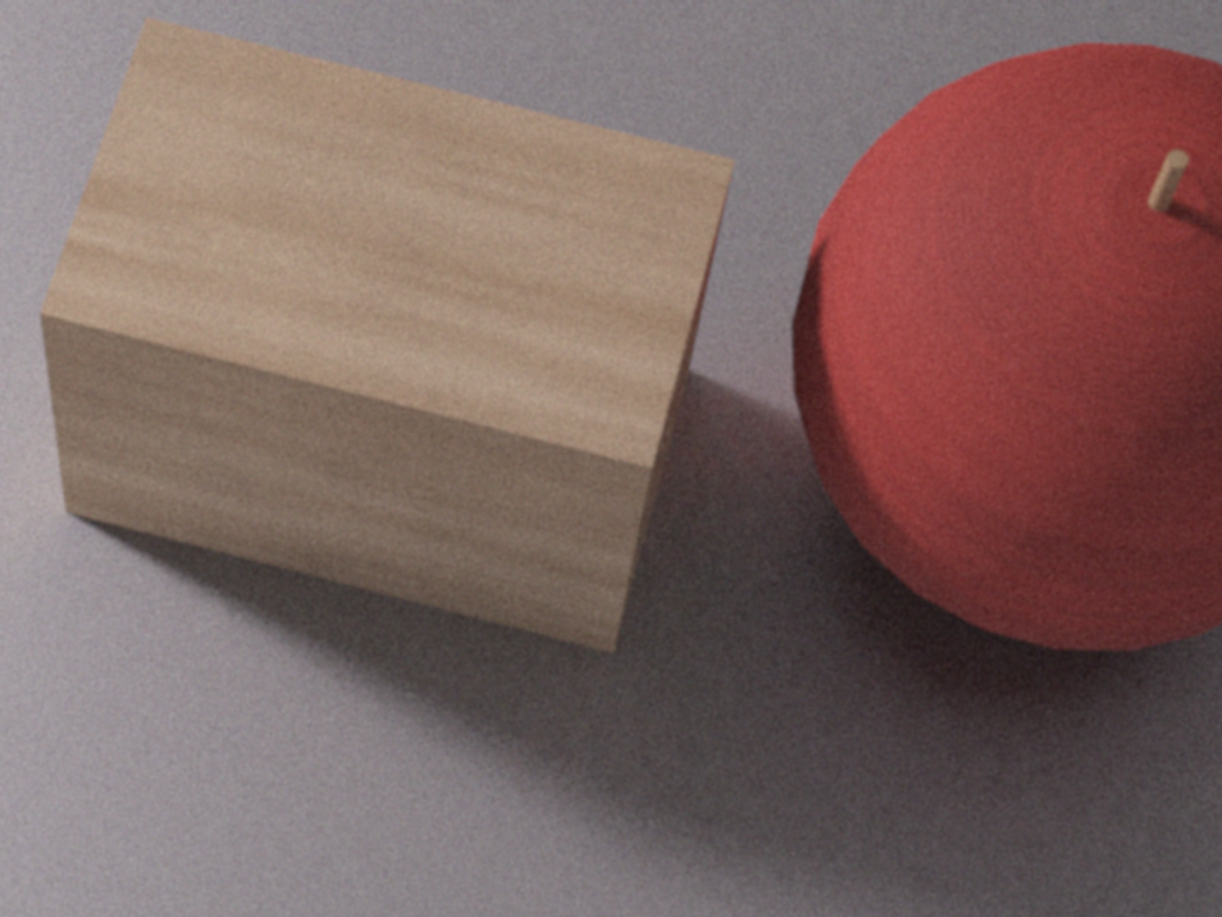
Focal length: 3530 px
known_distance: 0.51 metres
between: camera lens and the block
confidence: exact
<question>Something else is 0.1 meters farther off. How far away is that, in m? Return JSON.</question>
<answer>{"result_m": 0.61}</answer>
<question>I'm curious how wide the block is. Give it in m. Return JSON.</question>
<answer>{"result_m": 0.092}</answer>
